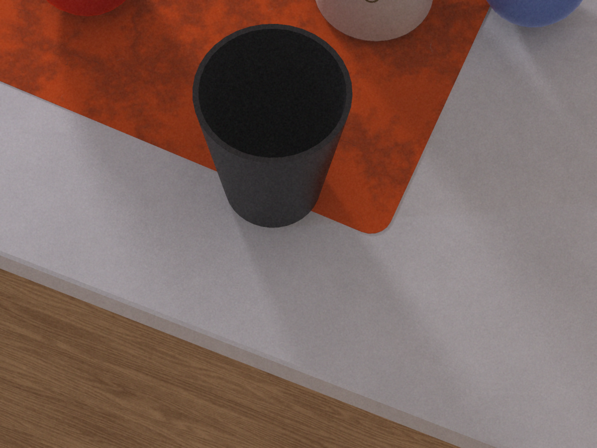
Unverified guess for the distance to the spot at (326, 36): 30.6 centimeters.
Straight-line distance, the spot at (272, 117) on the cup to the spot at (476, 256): 14 centimeters.
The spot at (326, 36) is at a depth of 74 centimeters.
